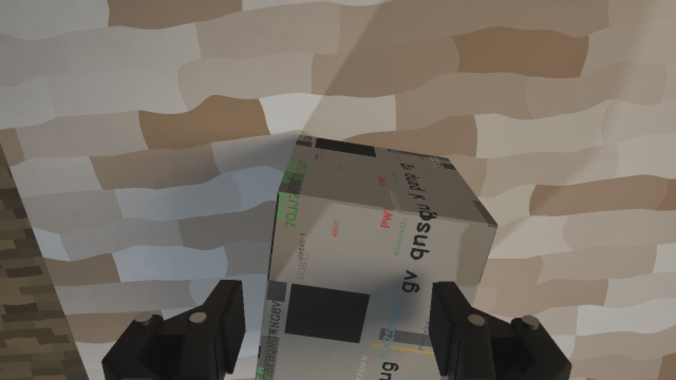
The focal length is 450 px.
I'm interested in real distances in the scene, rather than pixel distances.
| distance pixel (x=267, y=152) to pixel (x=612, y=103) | 167 mm |
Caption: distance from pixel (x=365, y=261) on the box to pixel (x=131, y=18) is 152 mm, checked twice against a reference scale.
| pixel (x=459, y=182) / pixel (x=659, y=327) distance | 173 mm |
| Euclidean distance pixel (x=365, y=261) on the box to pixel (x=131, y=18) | 152 mm |
